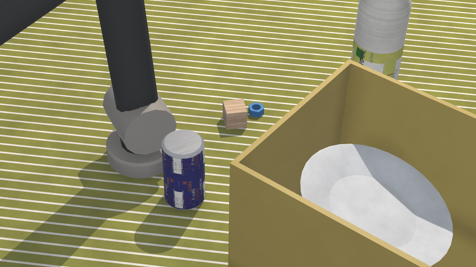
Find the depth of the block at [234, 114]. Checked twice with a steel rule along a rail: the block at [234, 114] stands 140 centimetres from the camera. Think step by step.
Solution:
Distance from the camera = 140.0 cm (given)
So the depth is 140.0 cm.
